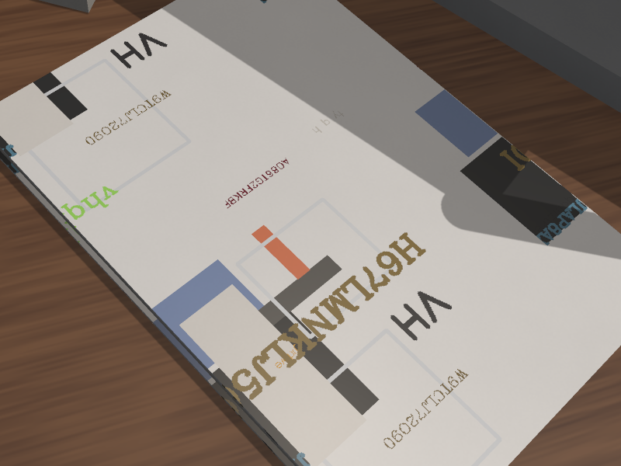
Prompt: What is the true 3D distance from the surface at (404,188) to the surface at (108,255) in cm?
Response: About 8.8 centimetres.

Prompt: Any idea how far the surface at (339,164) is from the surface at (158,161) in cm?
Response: About 5.3 centimetres.

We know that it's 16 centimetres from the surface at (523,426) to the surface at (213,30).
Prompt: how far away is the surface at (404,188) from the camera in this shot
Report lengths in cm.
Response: About 27.8 centimetres.

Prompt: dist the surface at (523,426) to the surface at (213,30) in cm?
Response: 16 centimetres.

